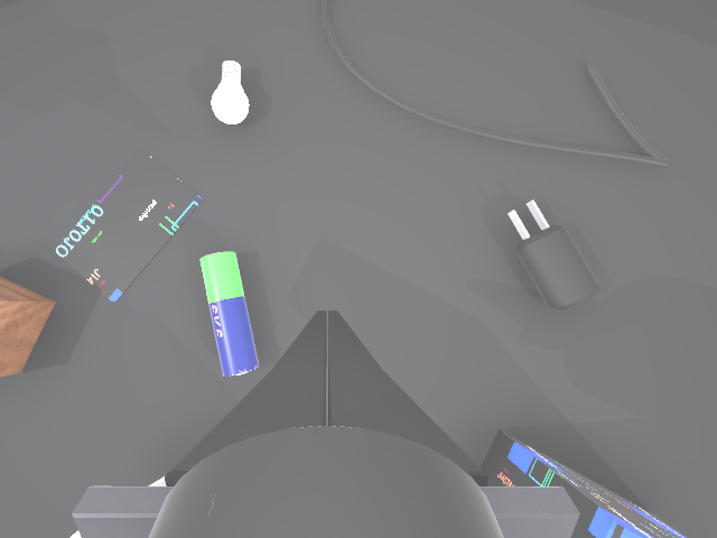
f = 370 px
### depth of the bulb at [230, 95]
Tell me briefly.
About 22 centimetres from the camera.

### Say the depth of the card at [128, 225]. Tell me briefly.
Looks like 23 centimetres.

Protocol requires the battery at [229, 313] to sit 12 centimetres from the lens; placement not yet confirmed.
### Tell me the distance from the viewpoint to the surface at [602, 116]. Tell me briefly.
Somewhere near 25 centimetres.

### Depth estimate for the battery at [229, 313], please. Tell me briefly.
21 centimetres.

